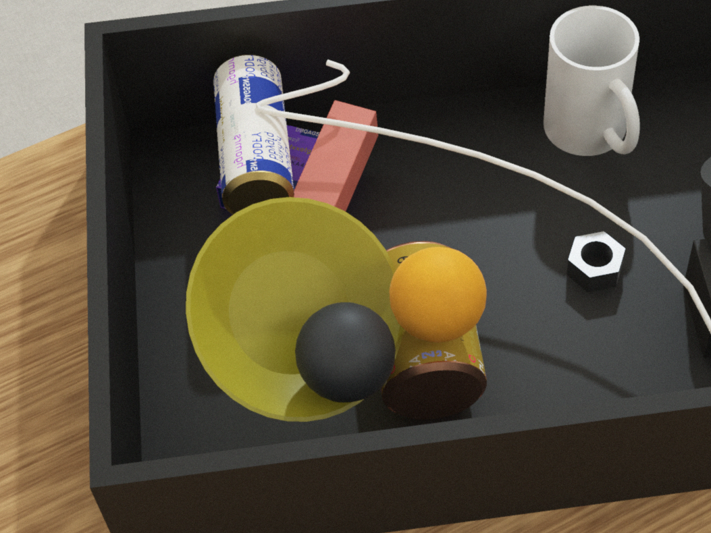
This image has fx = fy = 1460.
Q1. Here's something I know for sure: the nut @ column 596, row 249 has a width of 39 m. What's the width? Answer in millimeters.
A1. I think there's been a mix-up: it looks like 39 mm, not 39 m.

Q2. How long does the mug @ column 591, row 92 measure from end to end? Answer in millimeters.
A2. approximately 119 mm

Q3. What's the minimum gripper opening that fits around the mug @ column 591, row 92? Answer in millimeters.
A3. approximately 66 mm

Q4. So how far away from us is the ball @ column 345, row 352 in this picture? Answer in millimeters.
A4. approximately 936 mm

